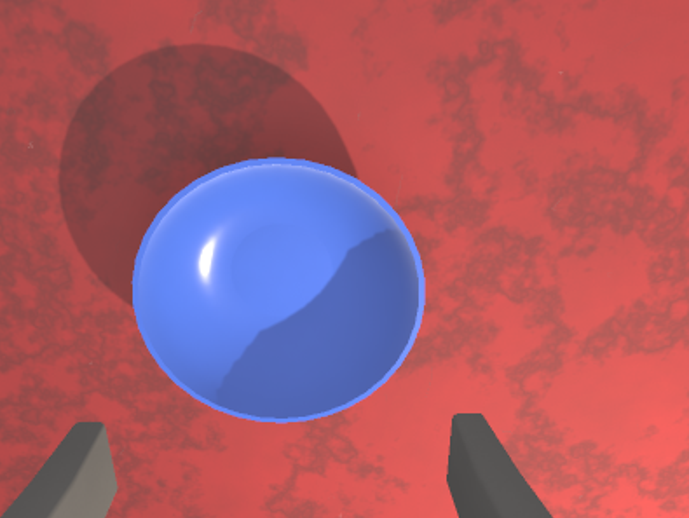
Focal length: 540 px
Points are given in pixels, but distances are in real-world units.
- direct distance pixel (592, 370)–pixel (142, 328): 11 inches
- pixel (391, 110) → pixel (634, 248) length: 7 inches
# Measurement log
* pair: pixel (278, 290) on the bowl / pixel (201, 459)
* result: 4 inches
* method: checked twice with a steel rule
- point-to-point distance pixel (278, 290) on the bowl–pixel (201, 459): 4 inches
